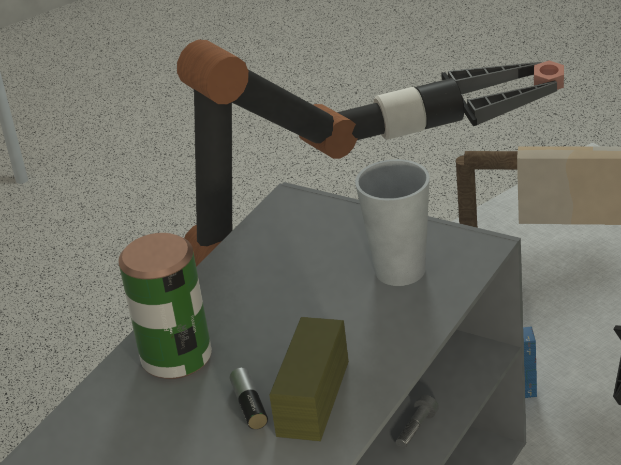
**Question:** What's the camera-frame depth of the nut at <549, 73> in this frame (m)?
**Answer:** 1.92 metres

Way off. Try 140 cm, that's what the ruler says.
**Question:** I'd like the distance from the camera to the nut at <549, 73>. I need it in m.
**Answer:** 1.4 metres

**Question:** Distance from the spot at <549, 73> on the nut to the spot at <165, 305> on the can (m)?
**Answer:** 0.6 metres

